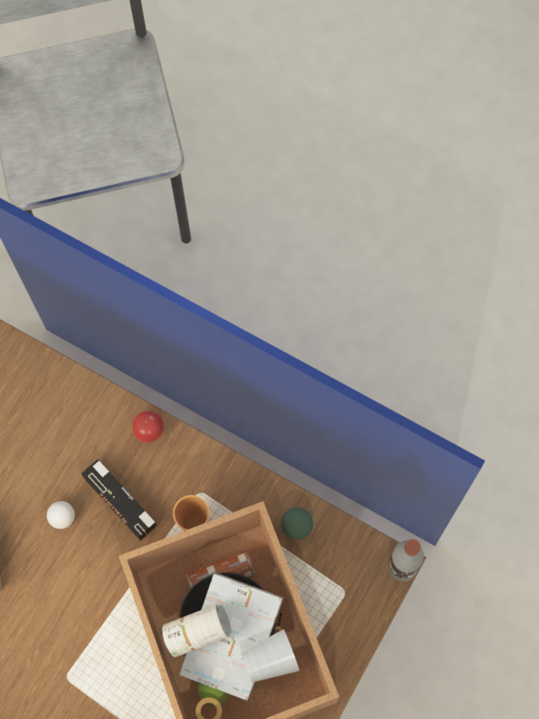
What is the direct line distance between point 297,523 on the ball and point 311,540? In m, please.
0.08

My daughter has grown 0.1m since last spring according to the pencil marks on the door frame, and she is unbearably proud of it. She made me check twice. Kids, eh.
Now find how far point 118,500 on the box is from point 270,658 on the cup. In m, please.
0.48

